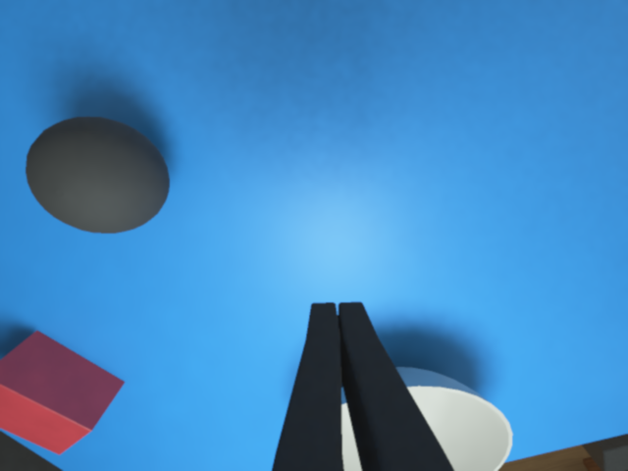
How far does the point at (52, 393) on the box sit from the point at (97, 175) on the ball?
0.228 m.

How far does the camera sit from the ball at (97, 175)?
0.136 m.

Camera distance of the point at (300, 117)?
0.182 m.

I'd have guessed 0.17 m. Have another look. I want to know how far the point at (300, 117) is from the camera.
0.182 m.

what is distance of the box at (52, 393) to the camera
0.239 m.

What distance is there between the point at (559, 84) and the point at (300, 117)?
0.164 m.

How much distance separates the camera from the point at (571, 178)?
0.199 m.

